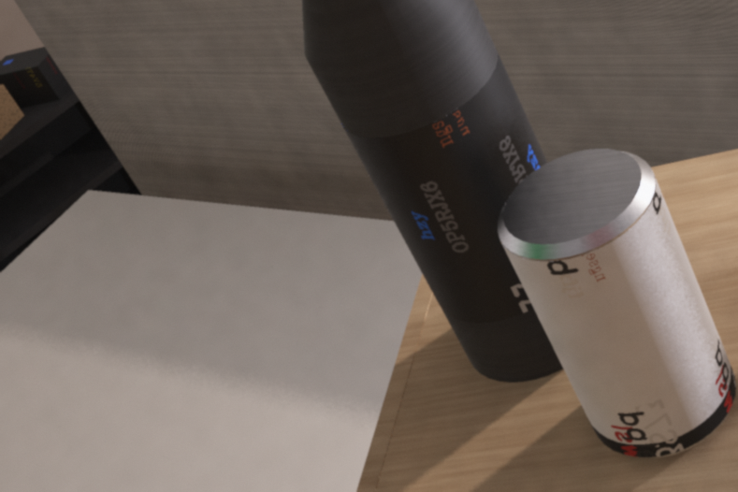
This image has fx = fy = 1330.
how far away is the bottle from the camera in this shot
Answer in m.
0.54 m
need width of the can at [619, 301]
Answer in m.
0.06 m
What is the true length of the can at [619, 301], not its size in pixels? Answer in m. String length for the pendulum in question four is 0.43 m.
0.13 m
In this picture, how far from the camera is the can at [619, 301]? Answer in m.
0.51 m
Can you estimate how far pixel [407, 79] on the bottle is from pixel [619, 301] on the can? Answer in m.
0.12 m
